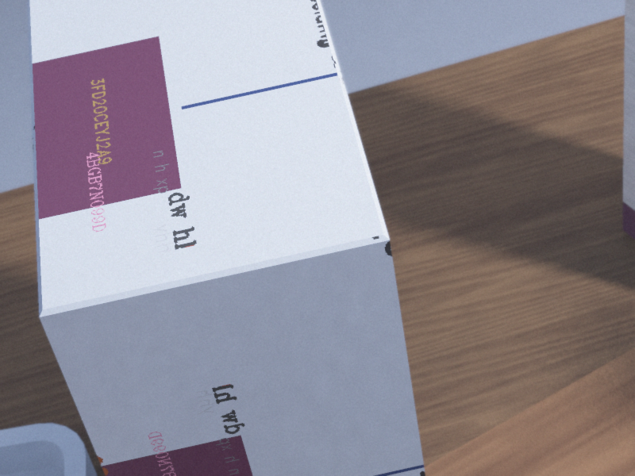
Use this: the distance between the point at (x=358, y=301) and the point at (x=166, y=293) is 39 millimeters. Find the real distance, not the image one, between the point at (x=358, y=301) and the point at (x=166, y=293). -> 39 millimeters
